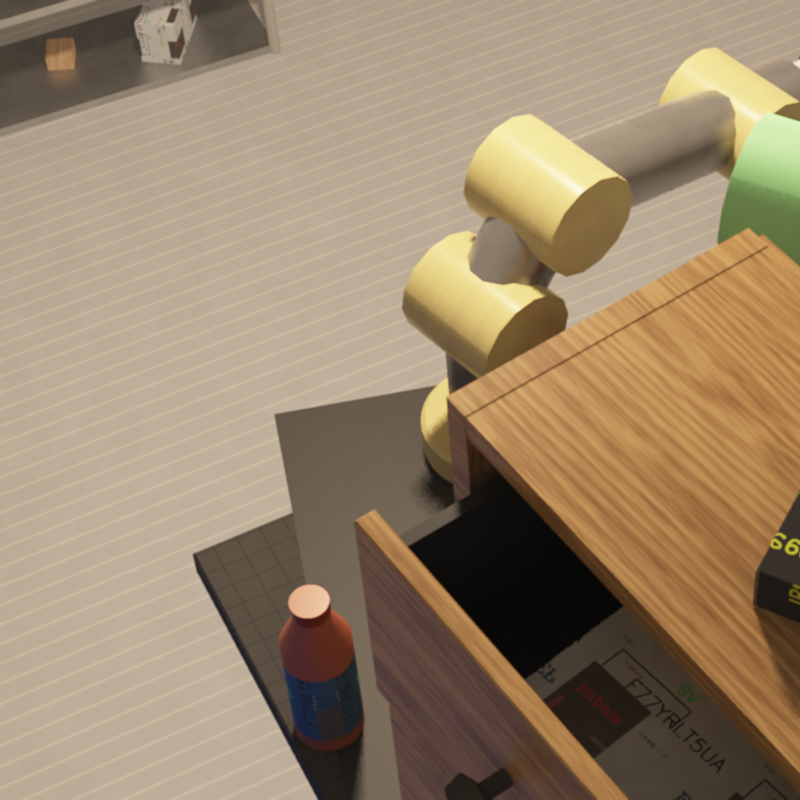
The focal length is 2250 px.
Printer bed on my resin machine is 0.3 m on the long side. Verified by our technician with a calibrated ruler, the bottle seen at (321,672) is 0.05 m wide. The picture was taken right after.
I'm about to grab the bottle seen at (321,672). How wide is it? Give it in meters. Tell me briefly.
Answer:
You said it's 0.05 m.
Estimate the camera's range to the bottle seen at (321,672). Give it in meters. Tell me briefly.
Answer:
1.57 m from the camera.
